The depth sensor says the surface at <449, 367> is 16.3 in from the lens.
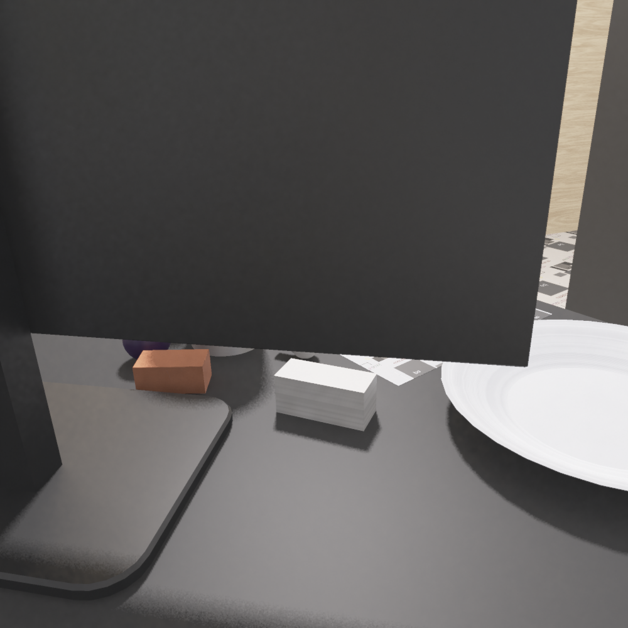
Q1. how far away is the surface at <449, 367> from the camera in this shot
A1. That's 16.3 in.

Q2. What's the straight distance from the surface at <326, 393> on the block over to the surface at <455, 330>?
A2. I get 5.6 in.

